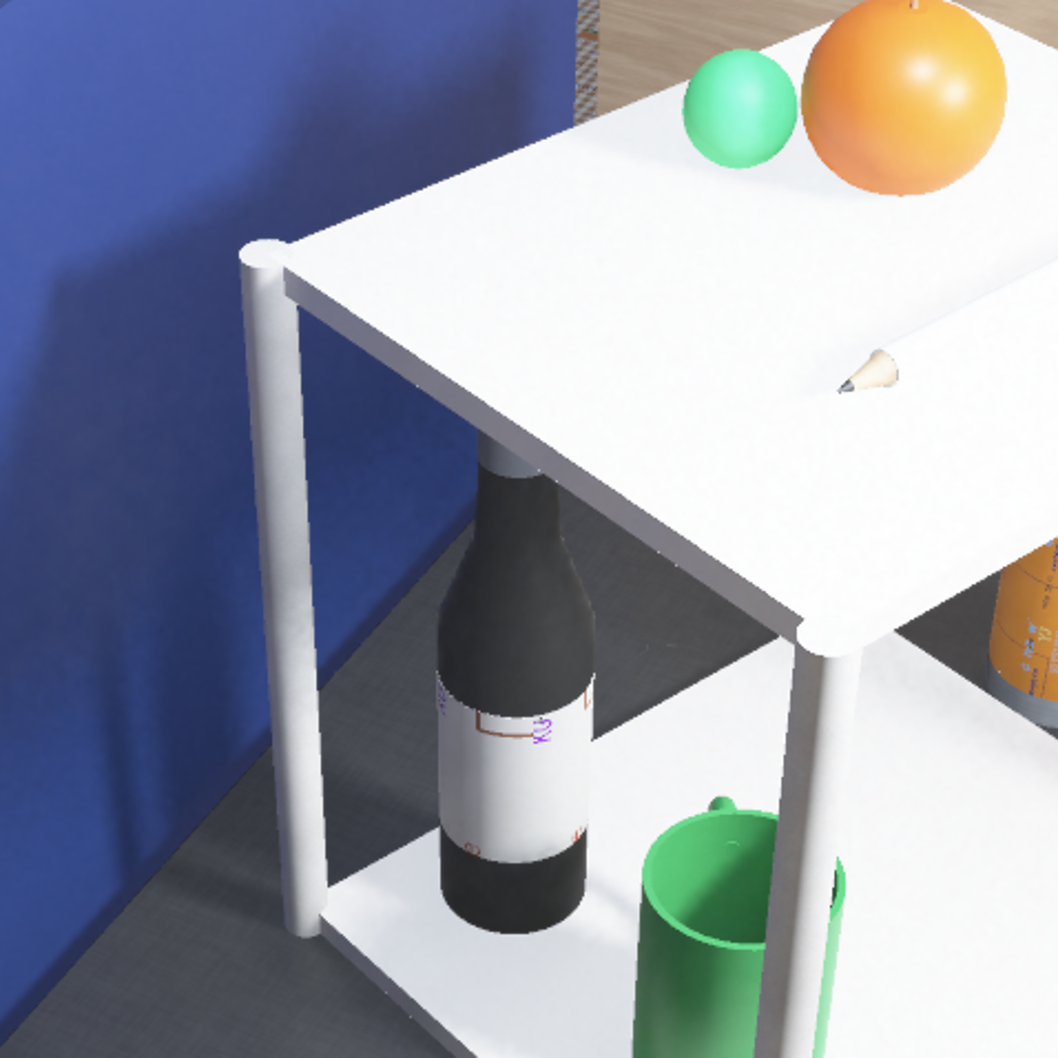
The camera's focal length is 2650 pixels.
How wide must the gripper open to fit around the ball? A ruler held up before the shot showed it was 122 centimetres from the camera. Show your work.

Distance ~ 122.0 cm (your figure)
Endpoints: (698, 149), (780, 68)
Size in pixels = sqrt((780 - 698)**2 + (149 - 68)**2) = 115 px
Actual size = distance * size in pixels / focal length = 122.0 * 115 / 2650 = 5.3 cm
